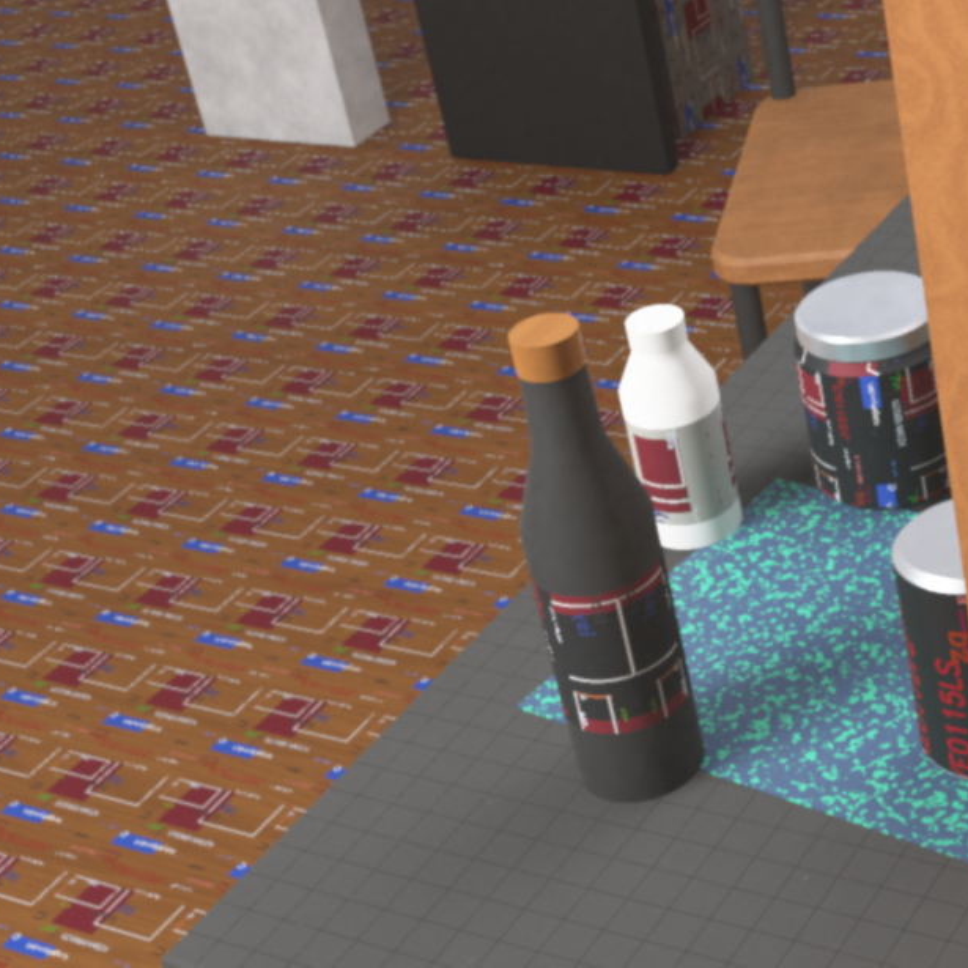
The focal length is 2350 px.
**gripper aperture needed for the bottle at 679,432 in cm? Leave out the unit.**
5

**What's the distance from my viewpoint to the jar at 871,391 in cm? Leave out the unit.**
121

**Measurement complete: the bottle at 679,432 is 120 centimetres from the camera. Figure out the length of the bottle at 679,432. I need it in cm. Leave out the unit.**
13

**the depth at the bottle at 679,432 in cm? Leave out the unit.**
120

